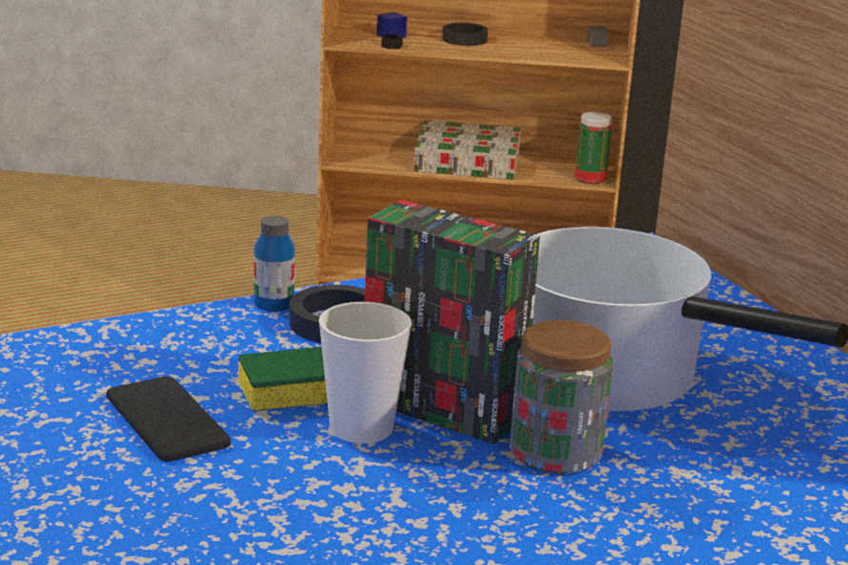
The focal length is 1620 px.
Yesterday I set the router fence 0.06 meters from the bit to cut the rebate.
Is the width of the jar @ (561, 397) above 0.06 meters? Yes.
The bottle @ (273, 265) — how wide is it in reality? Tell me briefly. Looks like 0.04 meters.
